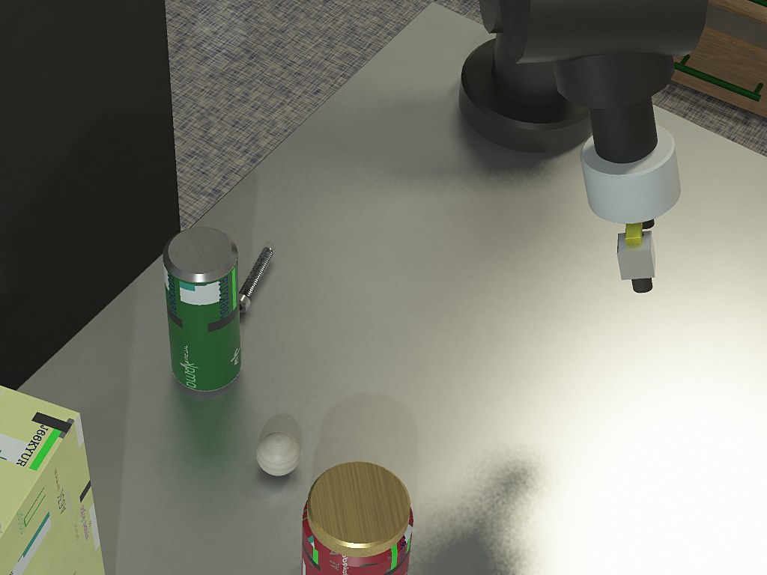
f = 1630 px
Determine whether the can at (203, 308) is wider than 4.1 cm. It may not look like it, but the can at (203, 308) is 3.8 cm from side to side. Nope
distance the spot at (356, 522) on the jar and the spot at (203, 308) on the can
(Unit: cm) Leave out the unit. 15.1
